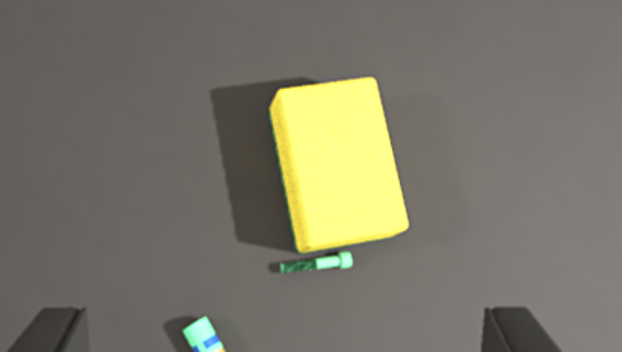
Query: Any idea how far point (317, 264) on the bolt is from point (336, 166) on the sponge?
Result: 6 cm
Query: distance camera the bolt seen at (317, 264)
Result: 46.8 cm
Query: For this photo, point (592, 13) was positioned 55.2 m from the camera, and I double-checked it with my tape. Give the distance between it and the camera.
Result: It looks closer to 55.2 cm, so I'd double-check that 55.2 m.
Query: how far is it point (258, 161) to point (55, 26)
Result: 14.4 cm
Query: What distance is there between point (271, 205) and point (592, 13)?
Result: 26.4 cm
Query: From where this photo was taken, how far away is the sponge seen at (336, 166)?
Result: 45.2 cm
